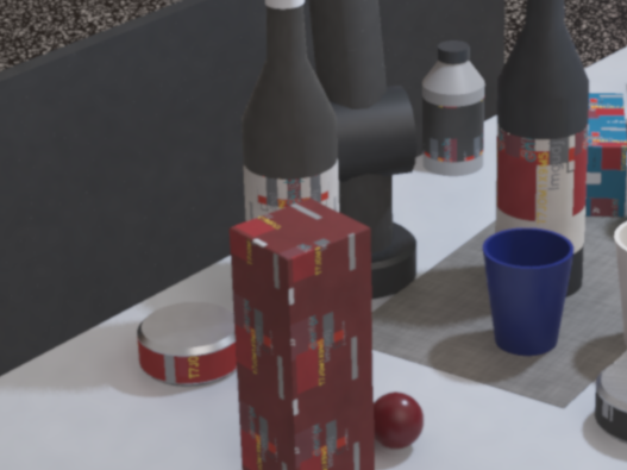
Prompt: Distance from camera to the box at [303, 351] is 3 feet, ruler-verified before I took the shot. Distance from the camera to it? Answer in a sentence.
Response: The camera is 3 feet from the box at [303, 351].

